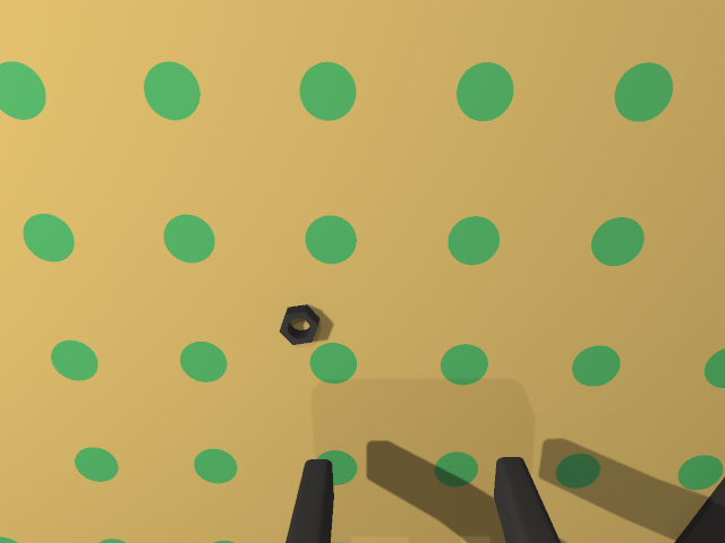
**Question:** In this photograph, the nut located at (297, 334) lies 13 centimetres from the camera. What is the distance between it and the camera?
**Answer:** 13 centimetres

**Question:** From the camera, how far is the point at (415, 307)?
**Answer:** ~13 centimetres

